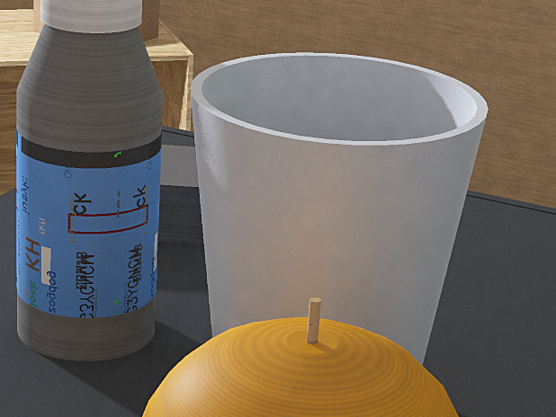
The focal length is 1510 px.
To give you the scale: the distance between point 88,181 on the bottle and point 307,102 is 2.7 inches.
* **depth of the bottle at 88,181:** 17.3 inches
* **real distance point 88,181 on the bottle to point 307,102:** 2.7 inches
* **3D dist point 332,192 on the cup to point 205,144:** 1.6 inches
